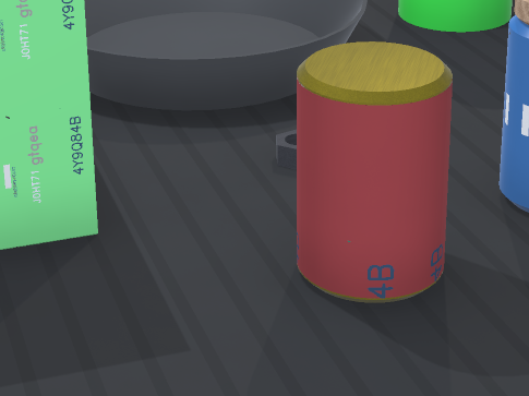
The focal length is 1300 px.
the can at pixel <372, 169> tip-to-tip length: 126 millimeters
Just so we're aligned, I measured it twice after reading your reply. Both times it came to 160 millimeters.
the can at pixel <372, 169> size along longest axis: 160 millimeters
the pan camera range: 1271 millimeters
